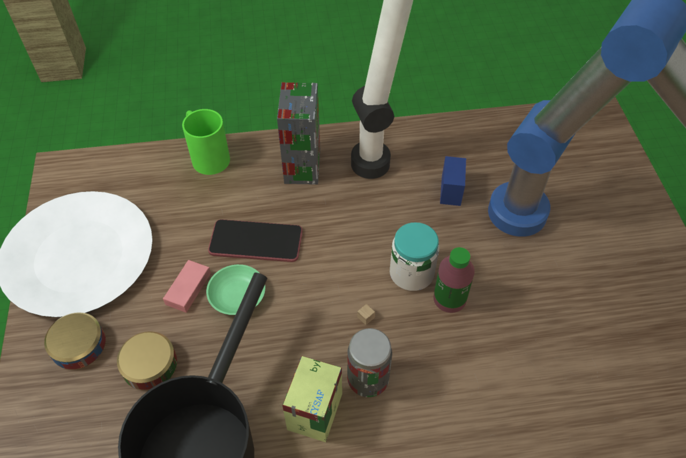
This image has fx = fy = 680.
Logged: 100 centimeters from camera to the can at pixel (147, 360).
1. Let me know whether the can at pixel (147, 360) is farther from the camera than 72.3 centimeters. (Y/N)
Y.
